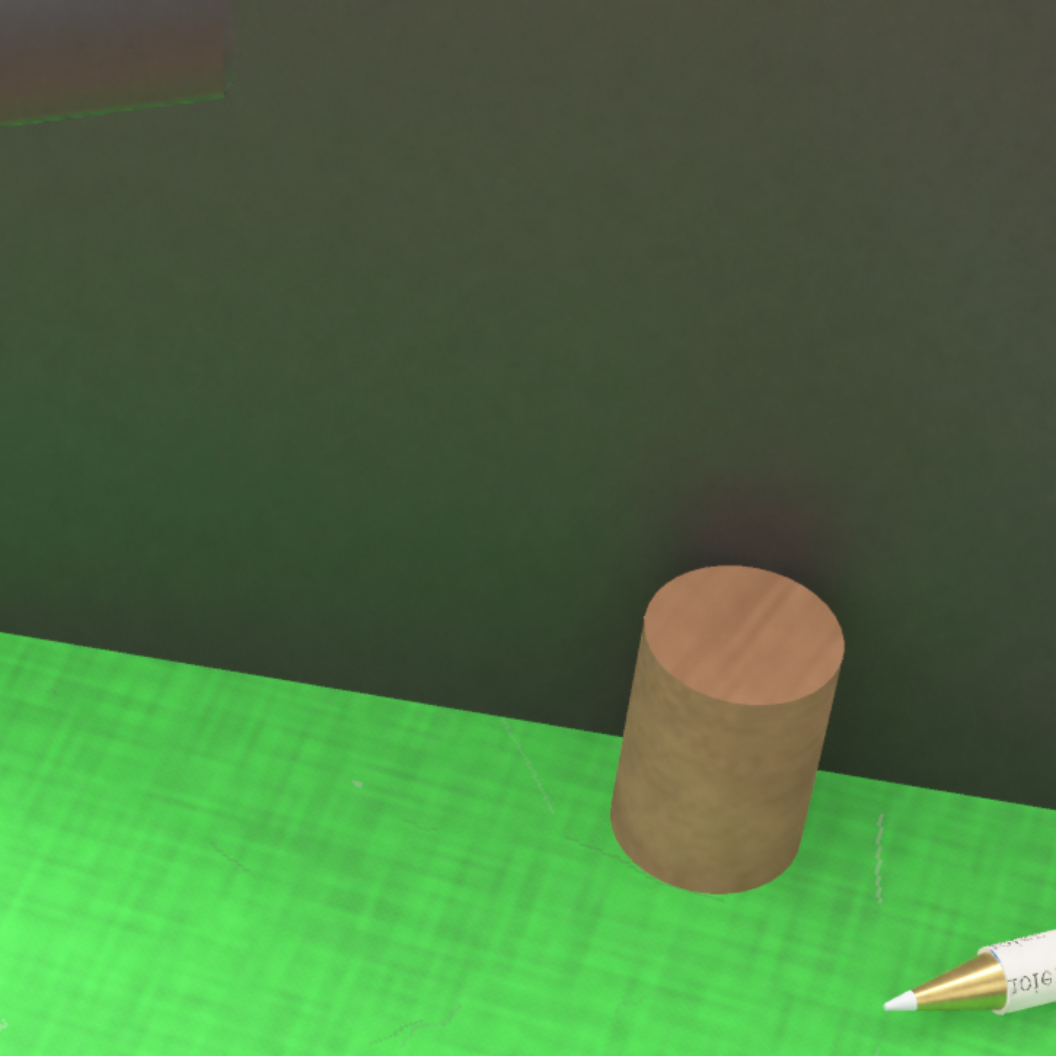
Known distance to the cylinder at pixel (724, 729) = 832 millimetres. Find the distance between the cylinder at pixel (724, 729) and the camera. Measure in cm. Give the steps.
Distance from the camera ≈ 83.2 cm, as given
Answer: 83.2 cm
